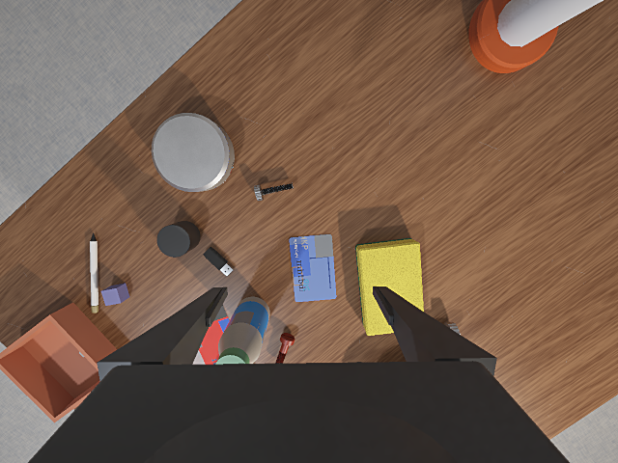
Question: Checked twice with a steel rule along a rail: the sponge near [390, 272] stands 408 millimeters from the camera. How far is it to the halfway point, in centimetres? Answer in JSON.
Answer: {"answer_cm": 20.4}

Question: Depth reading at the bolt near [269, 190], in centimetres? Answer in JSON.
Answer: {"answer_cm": 40.5}

